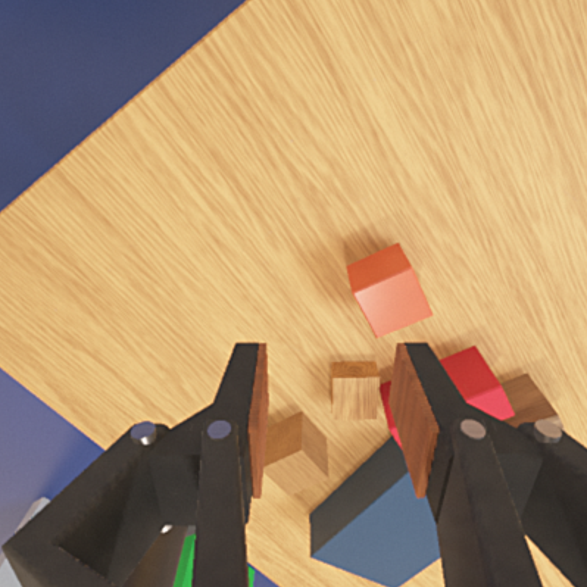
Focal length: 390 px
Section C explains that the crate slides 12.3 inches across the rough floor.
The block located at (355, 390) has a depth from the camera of 13.8 inches.
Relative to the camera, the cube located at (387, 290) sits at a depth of 10.8 inches.
